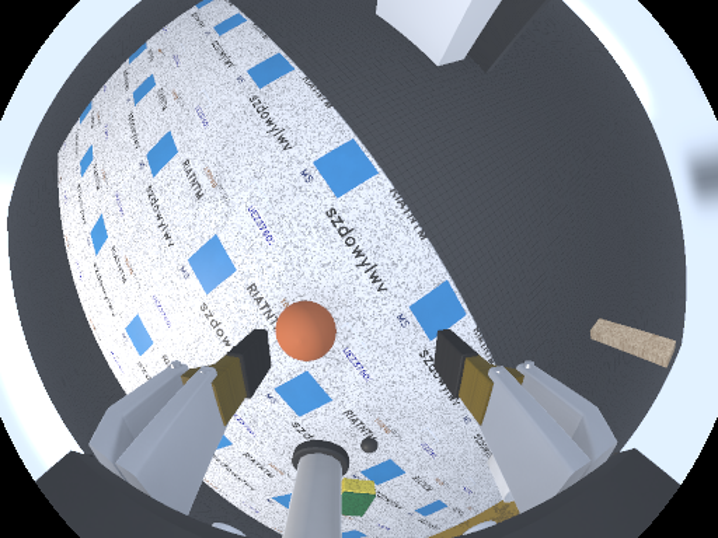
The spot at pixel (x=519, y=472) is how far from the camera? about 3.9 cm
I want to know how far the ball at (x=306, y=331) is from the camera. about 22.1 cm
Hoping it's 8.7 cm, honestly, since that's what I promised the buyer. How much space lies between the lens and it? about 22.1 cm
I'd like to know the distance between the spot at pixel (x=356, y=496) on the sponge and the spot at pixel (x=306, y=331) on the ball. about 32 cm
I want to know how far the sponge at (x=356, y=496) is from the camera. about 27 cm
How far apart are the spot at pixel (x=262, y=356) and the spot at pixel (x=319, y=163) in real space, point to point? about 23.8 cm
